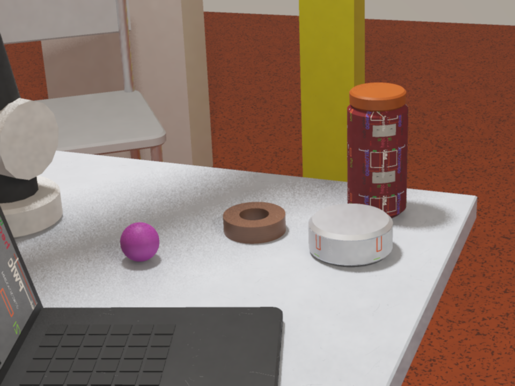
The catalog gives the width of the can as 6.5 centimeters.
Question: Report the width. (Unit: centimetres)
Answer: 6.5

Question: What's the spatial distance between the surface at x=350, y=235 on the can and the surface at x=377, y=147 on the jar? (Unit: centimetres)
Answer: 9.5

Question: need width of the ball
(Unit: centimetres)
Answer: 3.1

